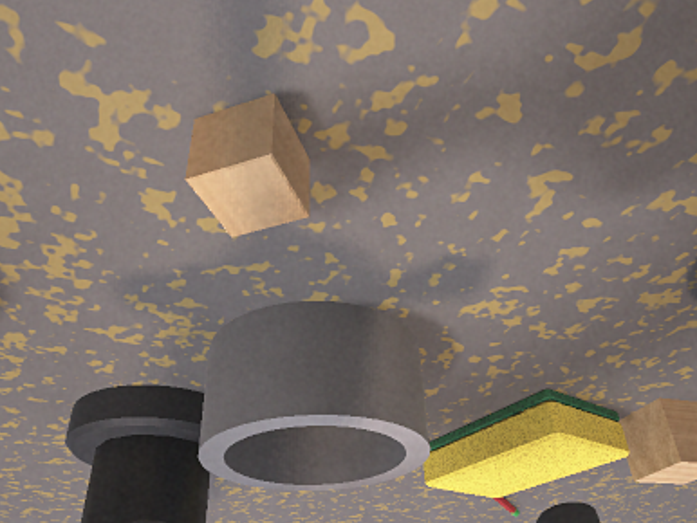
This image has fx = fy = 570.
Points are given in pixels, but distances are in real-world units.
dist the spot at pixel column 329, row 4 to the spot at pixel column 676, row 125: 10.1 cm.
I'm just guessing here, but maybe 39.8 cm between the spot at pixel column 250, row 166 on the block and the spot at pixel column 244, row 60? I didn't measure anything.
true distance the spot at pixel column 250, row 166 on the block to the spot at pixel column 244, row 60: 2.6 cm.
